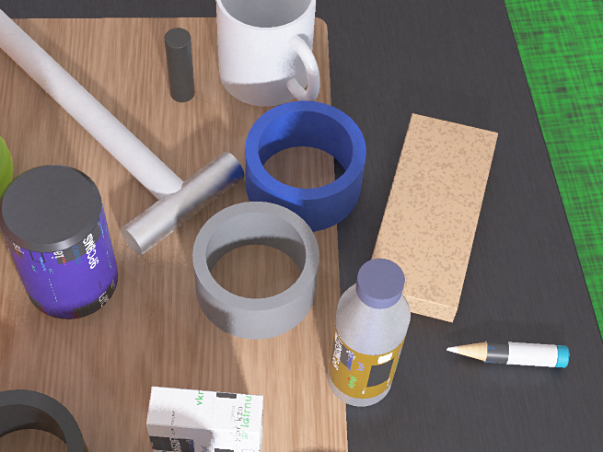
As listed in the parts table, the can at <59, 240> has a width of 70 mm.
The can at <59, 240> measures 70 mm across.
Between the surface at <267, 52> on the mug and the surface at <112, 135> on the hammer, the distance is 144 mm.
